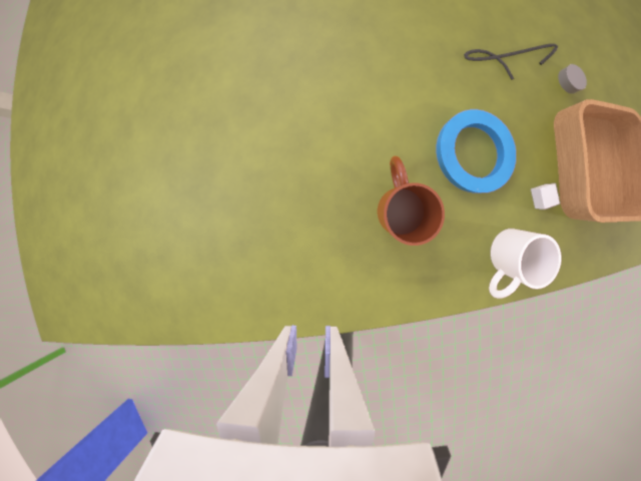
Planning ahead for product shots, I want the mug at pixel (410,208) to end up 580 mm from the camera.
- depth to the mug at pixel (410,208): 418 mm
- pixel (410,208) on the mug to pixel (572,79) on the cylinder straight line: 353 mm
